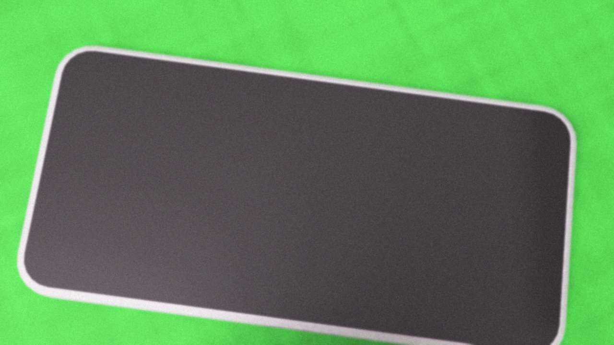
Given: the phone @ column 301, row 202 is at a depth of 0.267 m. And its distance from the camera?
0.267 m

